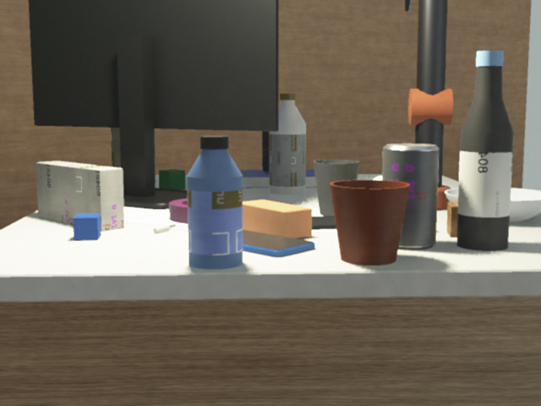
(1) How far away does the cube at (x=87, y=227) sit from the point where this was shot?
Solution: 0.906 m
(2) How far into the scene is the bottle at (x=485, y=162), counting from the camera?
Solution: 0.83 m
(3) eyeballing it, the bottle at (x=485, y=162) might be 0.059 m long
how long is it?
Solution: 0.231 m
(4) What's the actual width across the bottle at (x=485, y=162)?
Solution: 0.059 m
